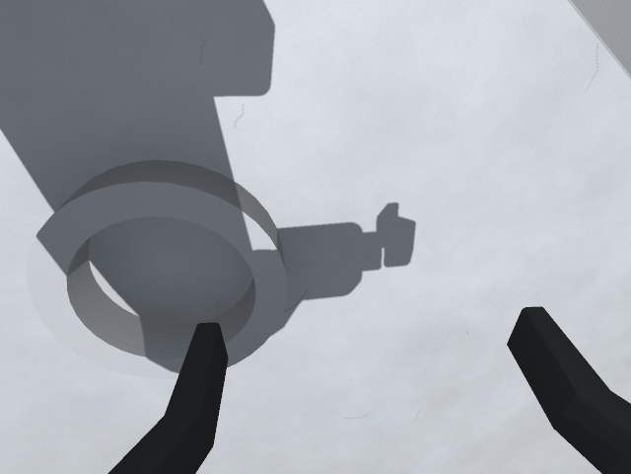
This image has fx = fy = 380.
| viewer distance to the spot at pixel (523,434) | 31 centimeters. |
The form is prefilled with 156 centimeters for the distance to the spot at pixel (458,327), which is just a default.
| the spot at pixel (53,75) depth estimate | 14 centimeters. |
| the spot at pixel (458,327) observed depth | 23 centimeters. |
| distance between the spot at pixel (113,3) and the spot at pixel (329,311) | 17 centimeters. |
